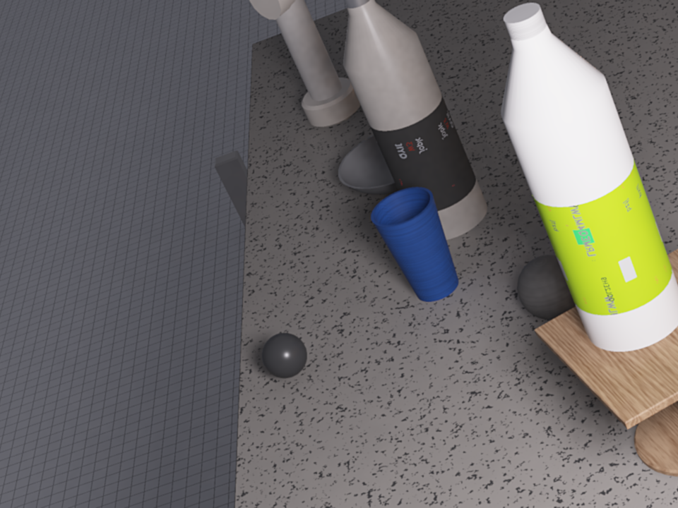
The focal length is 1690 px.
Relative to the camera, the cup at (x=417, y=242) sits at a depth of 1.8 m.
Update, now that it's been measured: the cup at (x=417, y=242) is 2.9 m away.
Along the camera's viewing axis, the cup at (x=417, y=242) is 2.9 m out.
